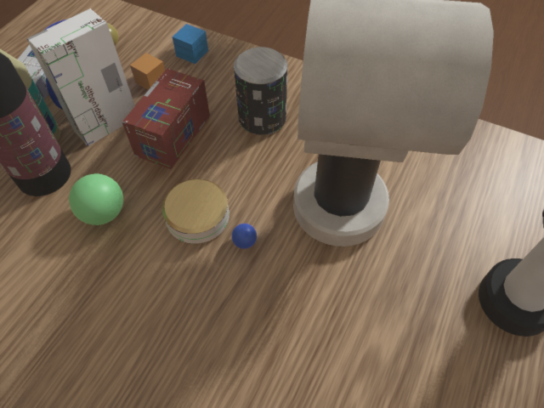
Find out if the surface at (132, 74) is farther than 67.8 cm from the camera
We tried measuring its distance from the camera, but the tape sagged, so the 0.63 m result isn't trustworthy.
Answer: Yes.
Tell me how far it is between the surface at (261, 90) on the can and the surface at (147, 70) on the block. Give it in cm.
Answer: 21.8
